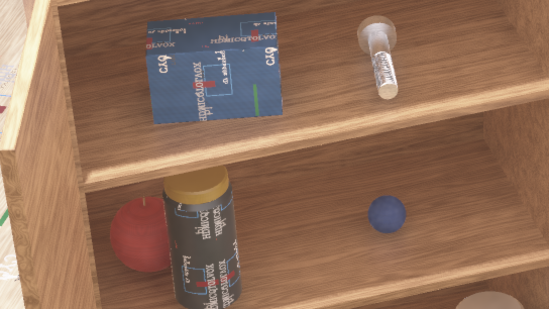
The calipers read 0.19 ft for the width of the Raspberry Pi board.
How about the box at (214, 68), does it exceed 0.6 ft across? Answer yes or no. no
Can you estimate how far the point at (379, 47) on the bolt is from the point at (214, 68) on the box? That's roughly 0.6 ft.
